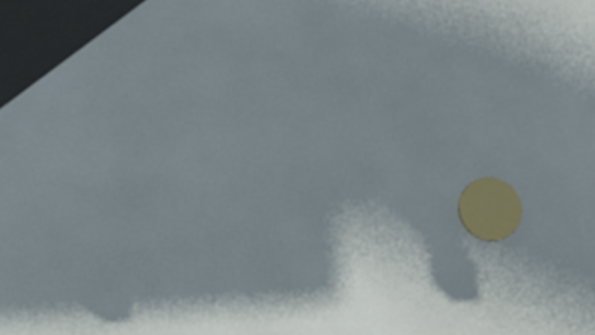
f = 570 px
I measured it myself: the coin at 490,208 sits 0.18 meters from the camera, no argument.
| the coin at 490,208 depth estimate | 0.18 meters. |
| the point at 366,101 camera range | 0.192 meters. |
